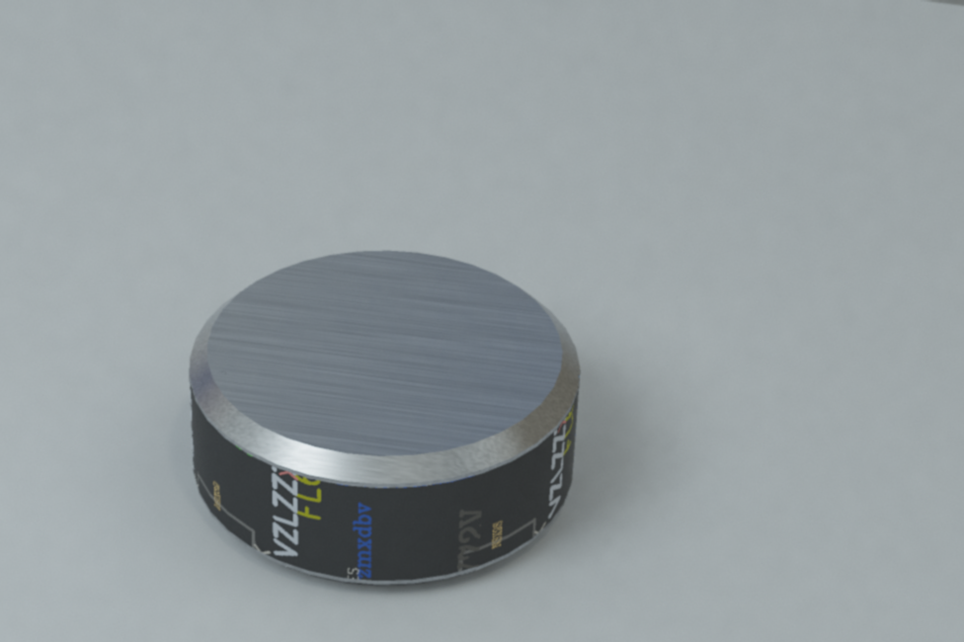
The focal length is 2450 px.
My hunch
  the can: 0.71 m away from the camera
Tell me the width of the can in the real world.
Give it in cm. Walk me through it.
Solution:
Distance ≈ 52.3 cm
Edge pixels: (191, 418), (576, 418)
Size in the image = 576 - 191 = 385 px
True size = distance * size in the image / focal length = 52.3 * 385 / 2450 = 8.2 cm
